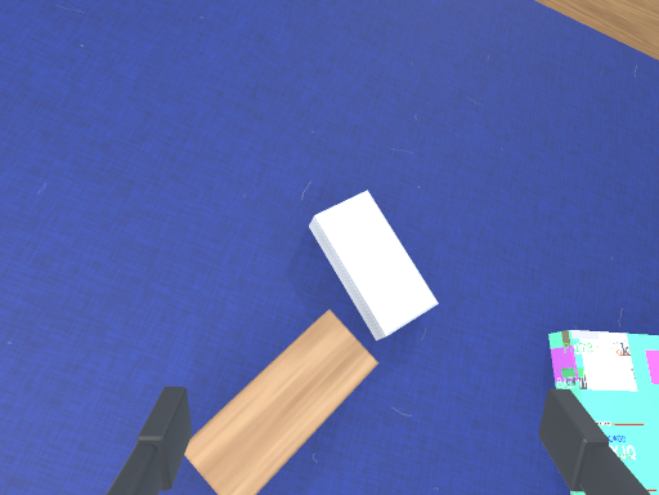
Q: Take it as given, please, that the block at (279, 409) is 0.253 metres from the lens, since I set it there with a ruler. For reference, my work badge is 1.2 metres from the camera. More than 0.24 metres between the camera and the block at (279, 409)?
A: yes
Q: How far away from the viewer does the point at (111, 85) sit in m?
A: 0.335
